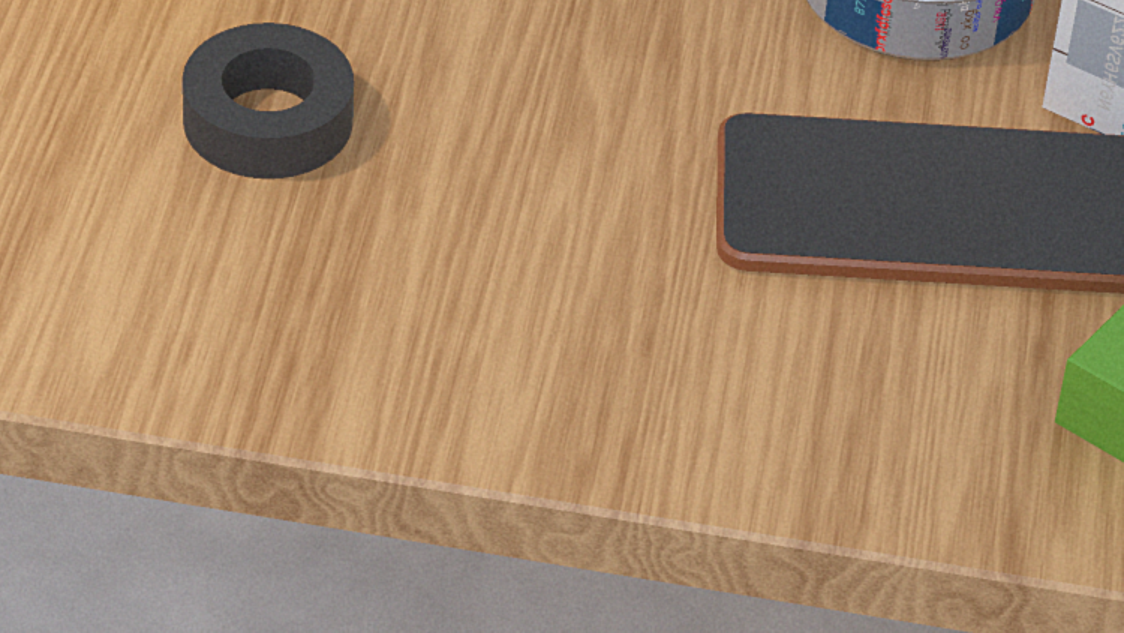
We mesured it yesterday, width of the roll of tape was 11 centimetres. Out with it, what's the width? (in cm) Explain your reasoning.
Actual span = 11.0 cm, as given
There's nothing to calculate: the width is 11.0 cm.
